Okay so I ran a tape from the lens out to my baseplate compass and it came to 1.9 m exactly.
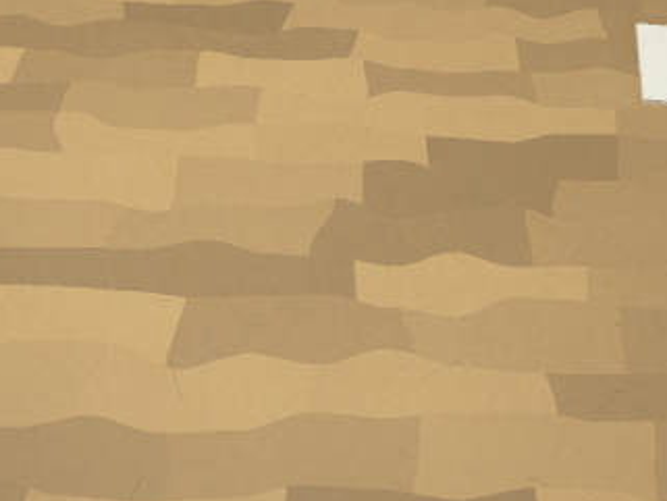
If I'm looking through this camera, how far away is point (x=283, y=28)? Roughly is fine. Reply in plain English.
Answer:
0.33 m from the camera.
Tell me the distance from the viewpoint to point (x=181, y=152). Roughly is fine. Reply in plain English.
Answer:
Estimated at 0.28 m.
